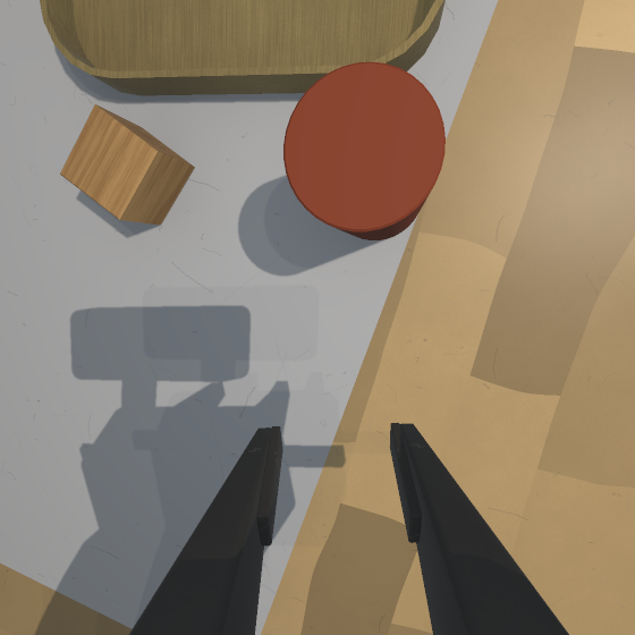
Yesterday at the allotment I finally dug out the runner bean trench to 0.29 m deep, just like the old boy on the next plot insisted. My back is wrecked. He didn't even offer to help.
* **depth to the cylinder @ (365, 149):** 0.102 m
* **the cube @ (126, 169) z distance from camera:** 0.163 m
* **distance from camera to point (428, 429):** 0.189 m
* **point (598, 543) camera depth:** 0.183 m
